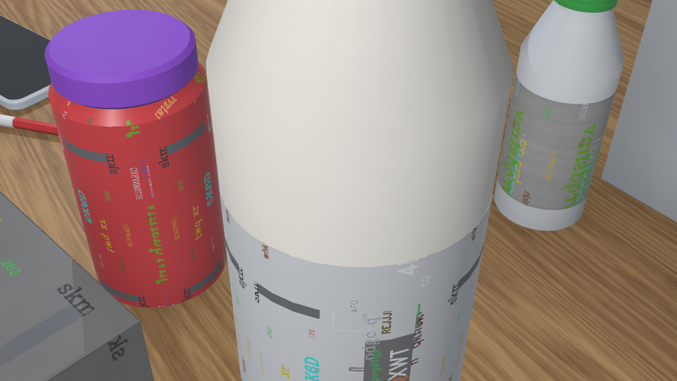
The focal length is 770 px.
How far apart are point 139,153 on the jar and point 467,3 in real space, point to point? 7.2 in.
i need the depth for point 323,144 6.4 in.
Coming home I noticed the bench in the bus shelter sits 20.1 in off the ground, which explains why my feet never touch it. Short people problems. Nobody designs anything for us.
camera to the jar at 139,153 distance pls 12.2 in.
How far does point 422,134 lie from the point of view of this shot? 6.4 in.
